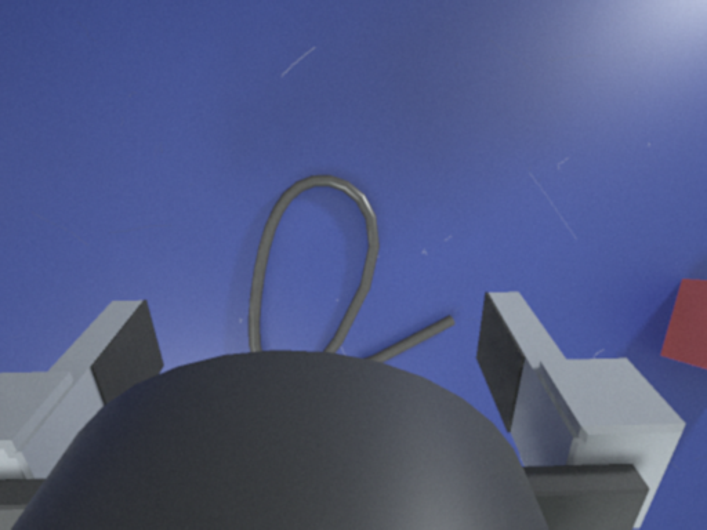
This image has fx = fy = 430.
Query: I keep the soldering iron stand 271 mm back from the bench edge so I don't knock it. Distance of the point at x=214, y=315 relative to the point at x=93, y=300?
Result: The distance from the point at x=93, y=300 to the point at x=214, y=315 is 57 mm.
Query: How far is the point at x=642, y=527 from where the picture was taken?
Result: The point at x=642, y=527 sits 250 mm from the camera.
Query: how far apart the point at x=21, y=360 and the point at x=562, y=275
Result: The 3D distance between the point at x=21, y=360 and the point at x=562, y=275 comes to 277 mm.
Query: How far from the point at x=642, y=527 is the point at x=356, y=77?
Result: A string stretched from the point at x=356, y=77 to the point at x=642, y=527 would measure 297 mm.
